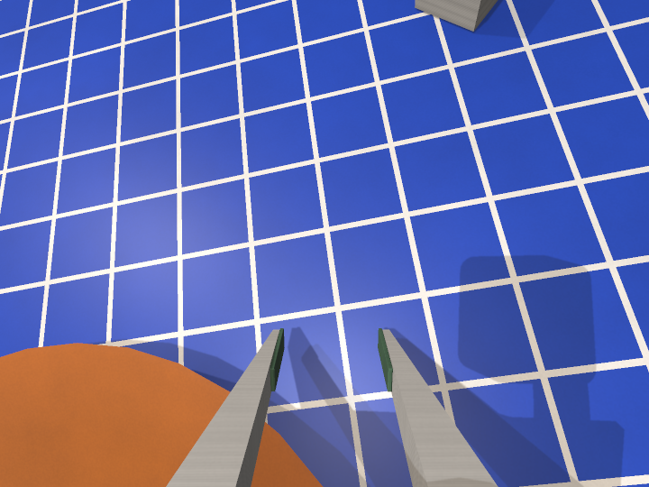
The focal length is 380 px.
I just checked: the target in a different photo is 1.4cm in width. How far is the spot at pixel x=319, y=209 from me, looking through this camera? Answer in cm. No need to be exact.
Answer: 16cm
